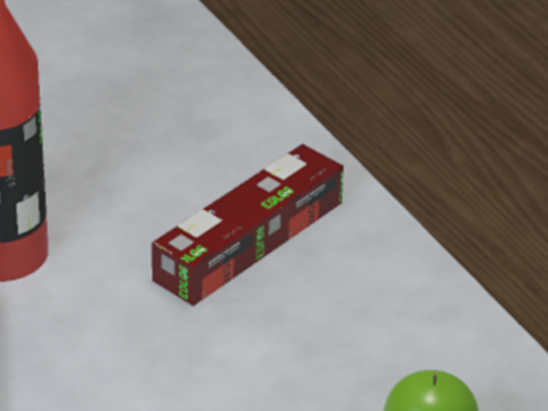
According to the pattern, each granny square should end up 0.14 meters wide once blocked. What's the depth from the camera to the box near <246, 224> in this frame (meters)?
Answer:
Its depth is about 1.7 meters.
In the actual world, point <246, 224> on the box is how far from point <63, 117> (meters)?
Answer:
Around 0.3 meters, point to point.
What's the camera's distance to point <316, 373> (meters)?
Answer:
Around 1.6 meters.
